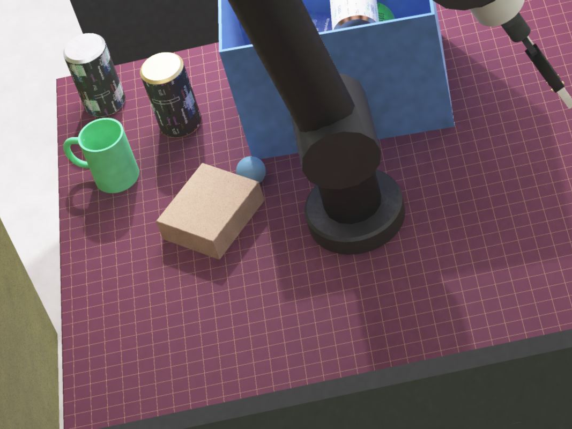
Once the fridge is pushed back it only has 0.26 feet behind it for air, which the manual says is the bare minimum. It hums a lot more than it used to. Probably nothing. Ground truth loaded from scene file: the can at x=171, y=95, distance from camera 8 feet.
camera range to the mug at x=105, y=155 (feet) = 7.9
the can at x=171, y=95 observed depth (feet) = 8
